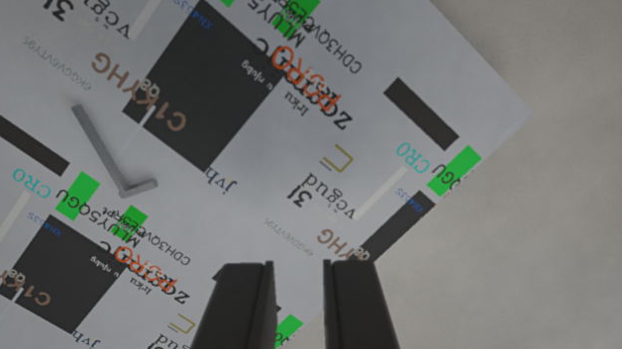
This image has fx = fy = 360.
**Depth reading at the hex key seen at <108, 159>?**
around 129 millimetres

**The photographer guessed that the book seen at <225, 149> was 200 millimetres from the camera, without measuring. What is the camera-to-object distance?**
around 131 millimetres

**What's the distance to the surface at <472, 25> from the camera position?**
around 145 millimetres

